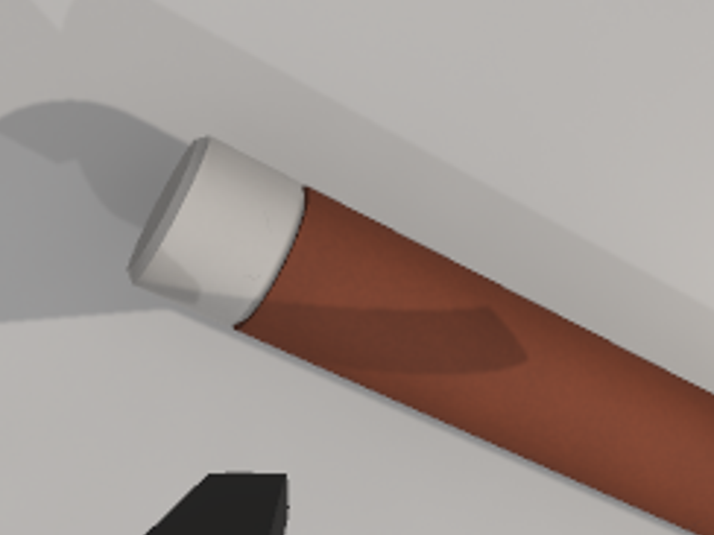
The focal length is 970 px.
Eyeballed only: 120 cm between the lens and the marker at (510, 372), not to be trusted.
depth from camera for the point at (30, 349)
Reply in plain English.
I'd say 11.5 cm.
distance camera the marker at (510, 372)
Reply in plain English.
Depth: 11 cm.
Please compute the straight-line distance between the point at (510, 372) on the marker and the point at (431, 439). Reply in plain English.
Looks like 2.3 cm.
